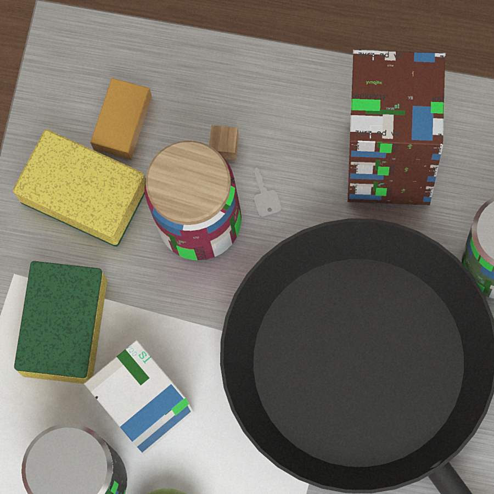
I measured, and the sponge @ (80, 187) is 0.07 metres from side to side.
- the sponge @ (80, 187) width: 0.07 metres
